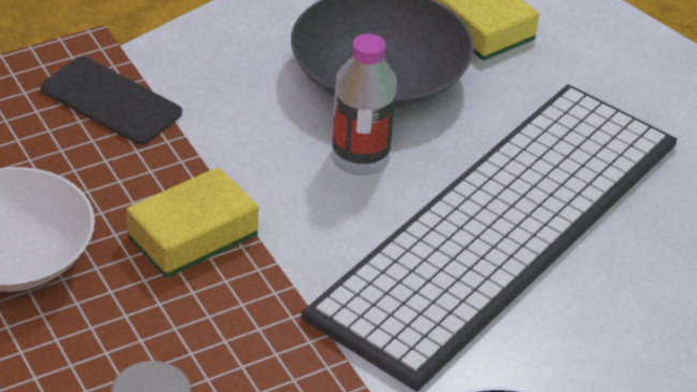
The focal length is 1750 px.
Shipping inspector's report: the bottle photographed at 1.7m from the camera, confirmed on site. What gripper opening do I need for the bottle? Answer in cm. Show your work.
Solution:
Distance from the camera = 170.0 cm (given)
Endpoints: (335, 102), (393, 107)
Span in pixels = sqrt((393 - 335)**2 + (107 - 102)**2) = 58 px
True span = distance from the camera * span in pixels / focal length = 170.0 * 58 / 1750 = 5.6 cm
